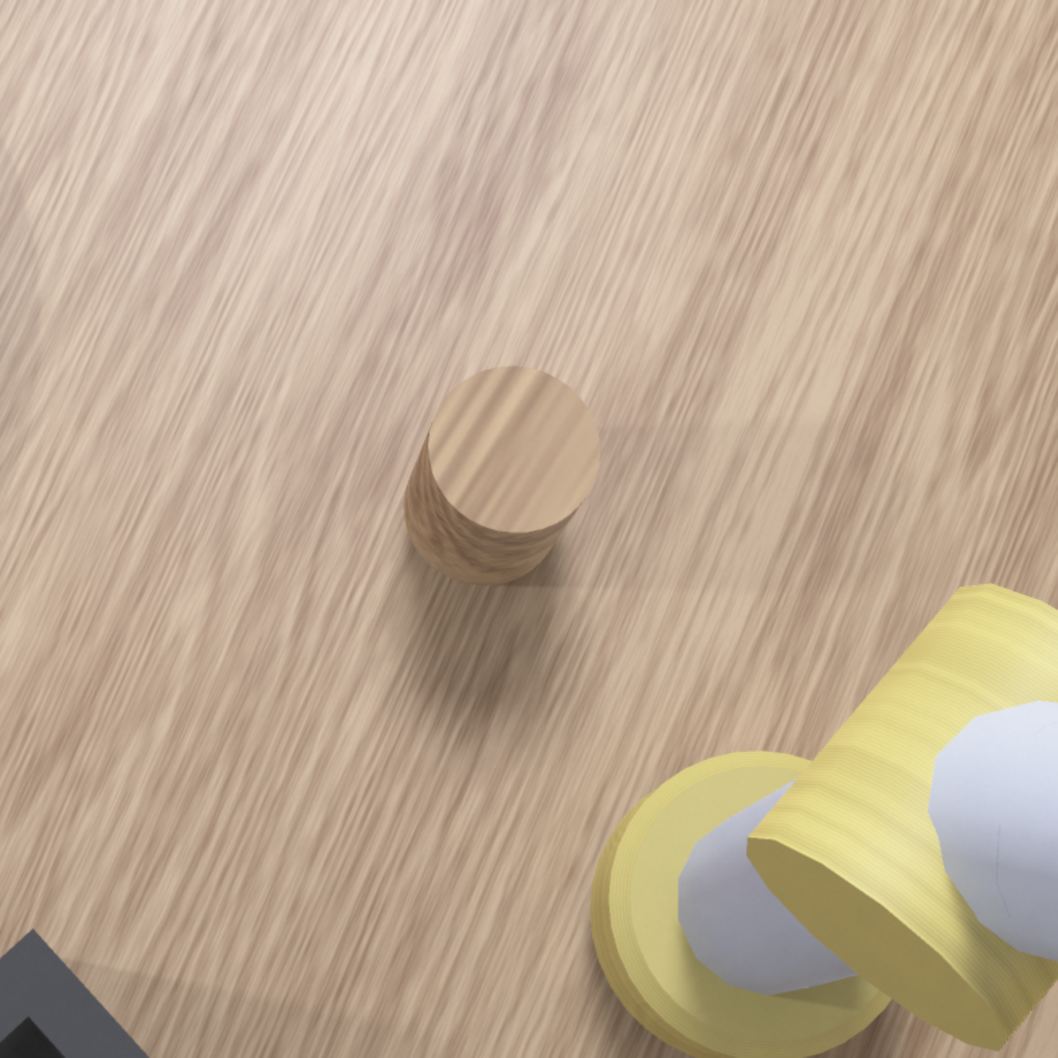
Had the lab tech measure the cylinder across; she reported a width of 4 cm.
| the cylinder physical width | 4 cm |
